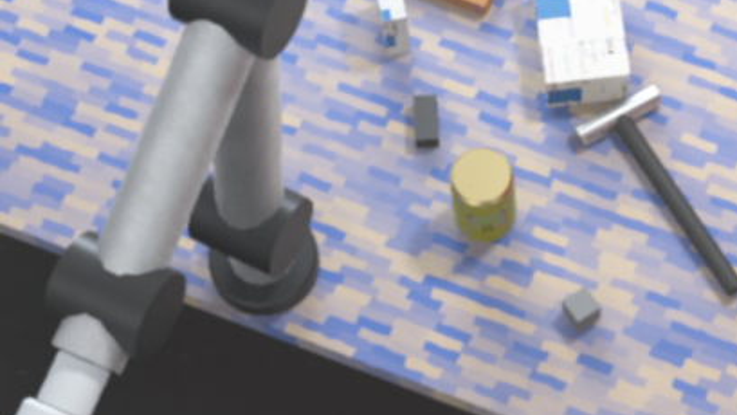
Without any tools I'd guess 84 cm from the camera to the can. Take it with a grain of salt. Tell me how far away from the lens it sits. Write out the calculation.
True span: about 7.0 cm
Edge pixels: (453, 198), (514, 191)
Span in the image = sqrt((514 - 453)^2 + (198 - 191)^2) = 61 px
Focal length: about 2330 px
Distance = focal length * true span / span in the image = 2330 * 7.0 / 61 = 267.4 cm
